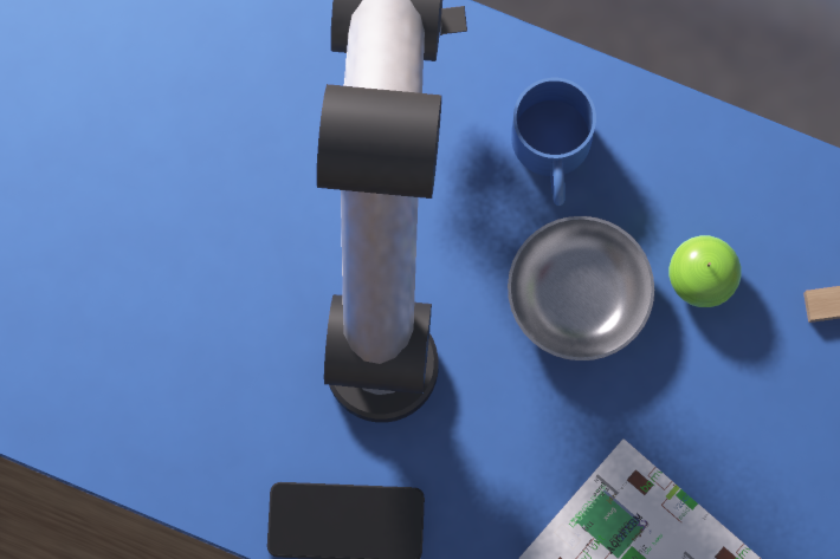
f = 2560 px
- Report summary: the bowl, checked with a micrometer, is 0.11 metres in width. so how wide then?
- 0.11 metres
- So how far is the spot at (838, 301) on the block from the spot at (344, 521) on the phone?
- around 0.41 metres
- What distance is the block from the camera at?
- around 1.94 metres
